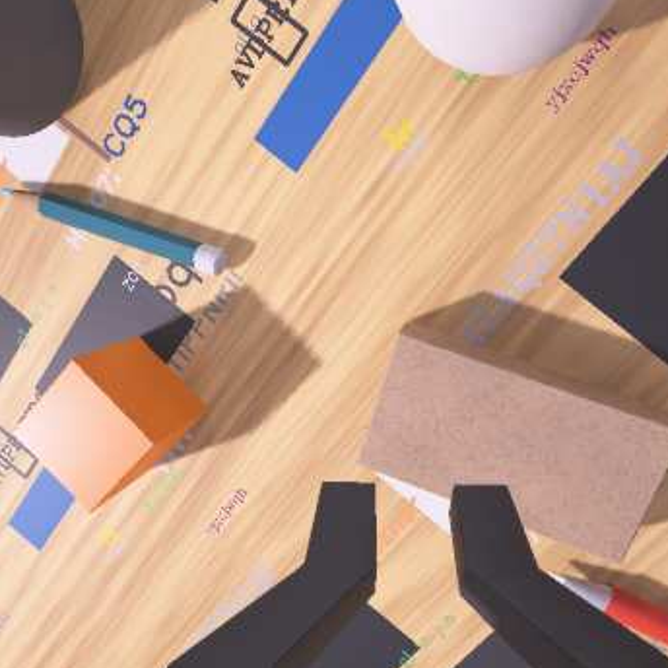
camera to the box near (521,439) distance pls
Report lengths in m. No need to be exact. 0.2 m
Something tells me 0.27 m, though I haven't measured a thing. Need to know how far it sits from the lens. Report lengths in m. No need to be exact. 0.2 m
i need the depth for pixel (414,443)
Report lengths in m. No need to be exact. 0.21 m
